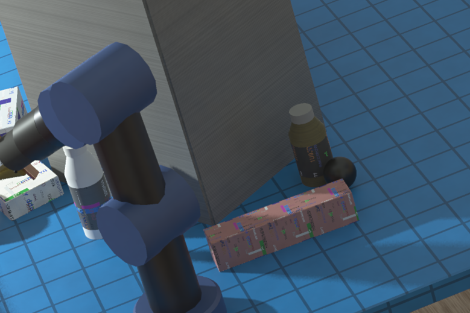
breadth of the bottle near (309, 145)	5 cm.
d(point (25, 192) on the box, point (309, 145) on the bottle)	41 cm.
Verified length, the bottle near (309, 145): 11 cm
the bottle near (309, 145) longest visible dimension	11 cm.
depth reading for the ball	277 cm.
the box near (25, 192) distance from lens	294 cm.
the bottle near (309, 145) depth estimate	279 cm.
